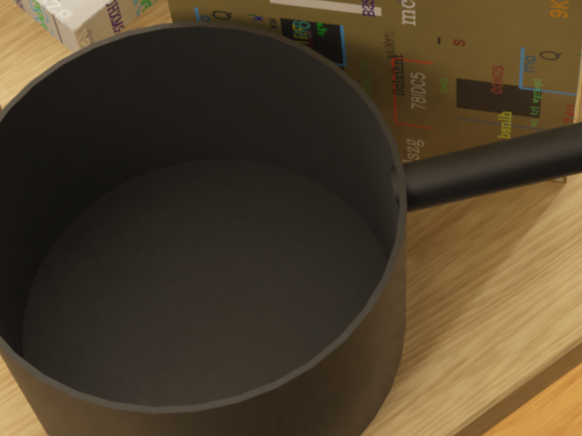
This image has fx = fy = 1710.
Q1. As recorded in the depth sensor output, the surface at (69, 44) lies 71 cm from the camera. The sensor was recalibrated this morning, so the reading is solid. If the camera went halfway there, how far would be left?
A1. 35.5 cm.

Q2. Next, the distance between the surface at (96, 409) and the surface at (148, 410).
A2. 1.8 cm.

